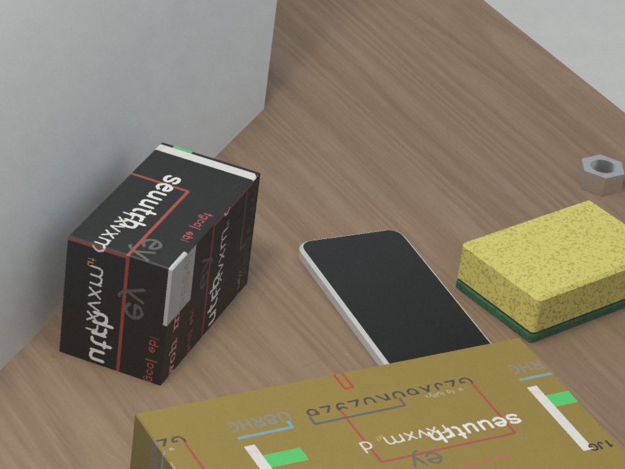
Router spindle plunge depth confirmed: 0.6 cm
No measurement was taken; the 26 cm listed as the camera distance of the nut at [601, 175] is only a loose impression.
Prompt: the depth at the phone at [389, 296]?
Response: ~142 cm

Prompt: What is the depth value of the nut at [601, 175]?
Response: ~156 cm

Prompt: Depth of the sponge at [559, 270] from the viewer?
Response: ~142 cm

